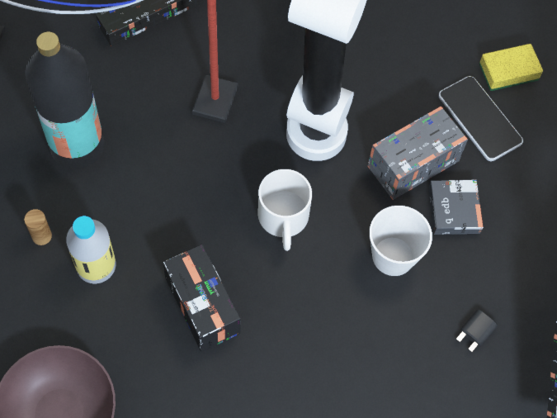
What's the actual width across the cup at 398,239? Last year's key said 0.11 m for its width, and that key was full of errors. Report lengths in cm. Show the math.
Distance from the camera ≈ 160.0 cm
Opposite edges: (374, 261), (421, 214)
Span in the image = sqrt((421 - 374)^2 + (261 - 214)^2) = 66 px
Focal length ≈ 1080 px
True span = distance from the camera * span in the image / focal length = 160.0 * 66 / 1080 = 9.8 cm
